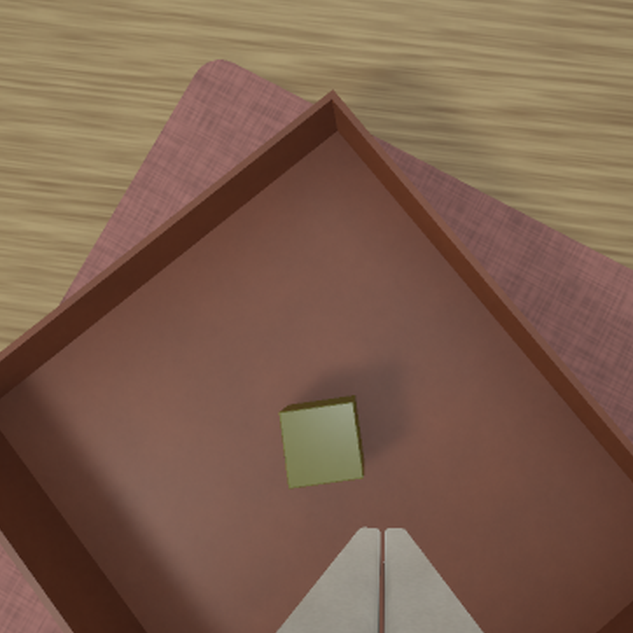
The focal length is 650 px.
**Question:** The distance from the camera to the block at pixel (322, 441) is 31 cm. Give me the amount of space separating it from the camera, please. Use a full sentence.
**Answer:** Along the camera's viewing axis, the block at pixel (322, 441) is 31 cm out.

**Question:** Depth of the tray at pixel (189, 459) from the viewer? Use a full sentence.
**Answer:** The tray at pixel (189, 459) is at a depth of 35.1 cm.

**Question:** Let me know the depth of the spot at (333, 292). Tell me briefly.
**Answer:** The depth at the spot at (333, 292) is 34.7 cm.

